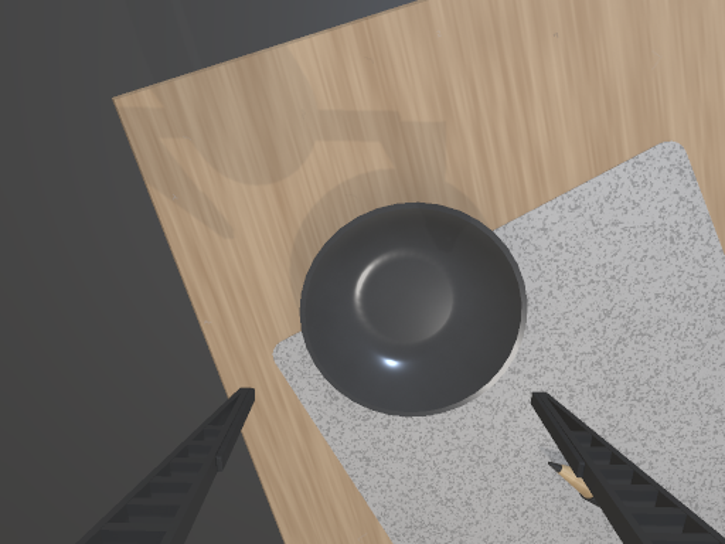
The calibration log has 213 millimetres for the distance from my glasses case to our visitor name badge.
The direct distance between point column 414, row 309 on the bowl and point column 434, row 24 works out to 152 millimetres.
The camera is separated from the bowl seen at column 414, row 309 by 257 millimetres.
